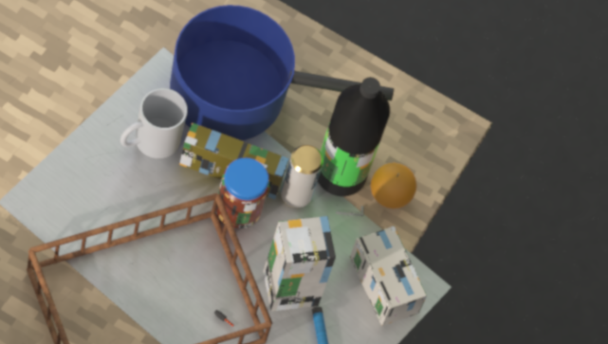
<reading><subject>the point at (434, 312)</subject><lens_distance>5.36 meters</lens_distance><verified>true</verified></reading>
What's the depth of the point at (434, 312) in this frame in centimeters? 536 cm
